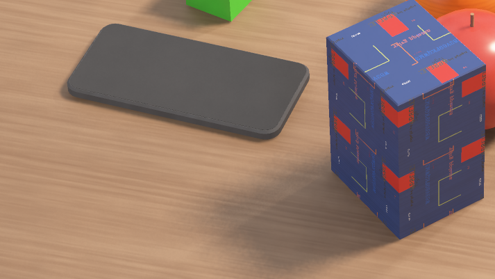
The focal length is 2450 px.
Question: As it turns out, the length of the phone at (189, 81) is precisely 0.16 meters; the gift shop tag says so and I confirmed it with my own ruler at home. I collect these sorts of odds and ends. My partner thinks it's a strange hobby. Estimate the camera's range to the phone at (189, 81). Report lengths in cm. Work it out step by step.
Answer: True size: about 16.0 cm (your figure)
Opposite edges: (81, 57), (295, 104)
Apparent size = sqrt((295 - 81)^2 + (104 - 57)^2) = 219 px
Distance = focal length * true size / apparent size = 2450 * 16.0 / 219 = 179.0 cm
